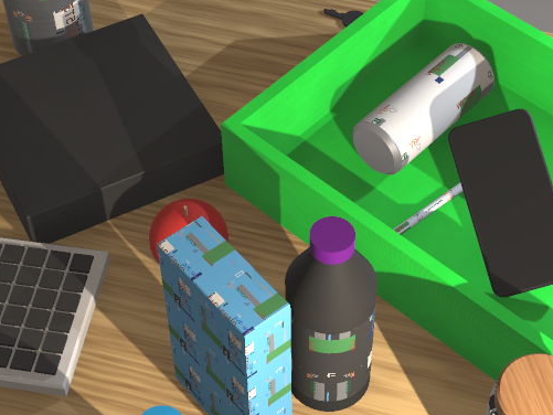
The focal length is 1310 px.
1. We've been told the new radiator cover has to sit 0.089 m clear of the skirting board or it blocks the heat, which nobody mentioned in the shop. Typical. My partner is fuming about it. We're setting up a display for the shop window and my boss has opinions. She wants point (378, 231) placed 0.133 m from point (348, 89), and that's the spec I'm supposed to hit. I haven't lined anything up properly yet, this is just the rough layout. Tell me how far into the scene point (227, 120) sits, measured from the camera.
1.054 m
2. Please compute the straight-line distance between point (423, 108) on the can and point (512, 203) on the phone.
0.118 m
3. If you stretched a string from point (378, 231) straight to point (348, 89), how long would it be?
0.218 m
